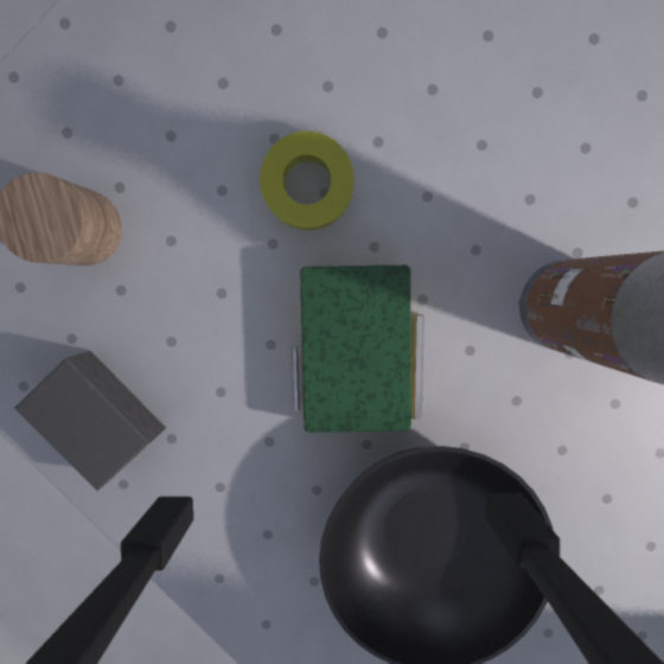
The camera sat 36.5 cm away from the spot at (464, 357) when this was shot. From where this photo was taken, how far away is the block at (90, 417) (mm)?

333 mm

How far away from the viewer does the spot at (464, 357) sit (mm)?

365 mm

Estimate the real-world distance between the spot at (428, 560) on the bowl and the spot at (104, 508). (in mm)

242 mm

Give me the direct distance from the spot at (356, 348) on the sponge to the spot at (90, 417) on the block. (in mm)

179 mm

